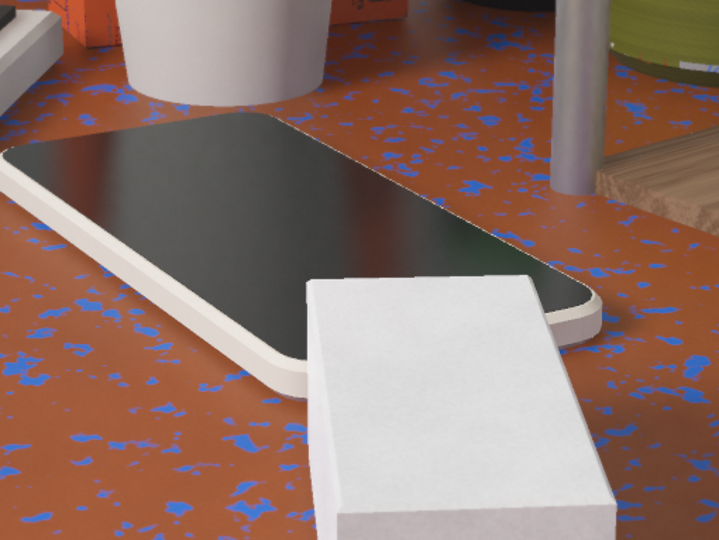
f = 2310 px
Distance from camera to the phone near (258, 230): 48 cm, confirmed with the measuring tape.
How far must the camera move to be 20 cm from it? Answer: 28 cm
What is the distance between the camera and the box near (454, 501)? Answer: 30.6 cm
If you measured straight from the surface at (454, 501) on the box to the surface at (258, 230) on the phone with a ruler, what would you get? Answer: 18.1 cm
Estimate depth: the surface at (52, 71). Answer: 62 cm
